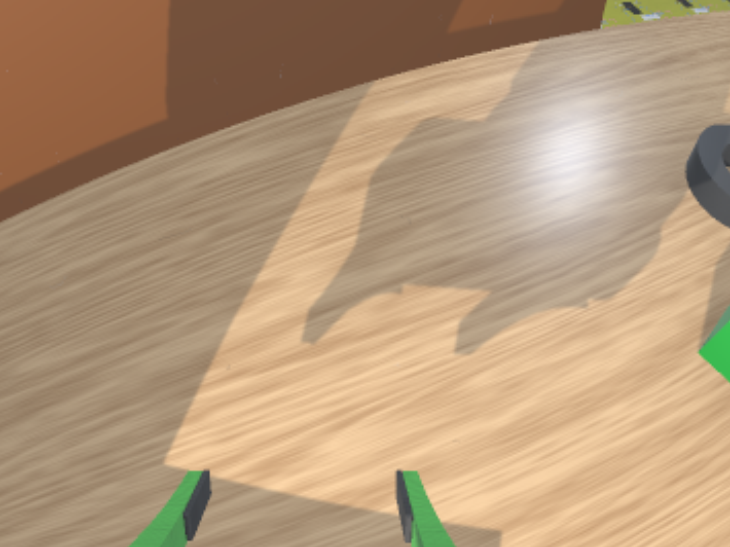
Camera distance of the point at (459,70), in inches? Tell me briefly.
The z-distance from the camera to the point at (459,70) is 12.7 inches.
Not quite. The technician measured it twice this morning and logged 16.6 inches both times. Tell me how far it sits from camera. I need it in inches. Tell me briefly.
The point at (459,70) sits 16.6 inches from the camera.
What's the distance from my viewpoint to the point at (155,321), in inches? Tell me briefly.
Seen from the camera, the point at (155,321) lies at a depth of 12.6 inches.
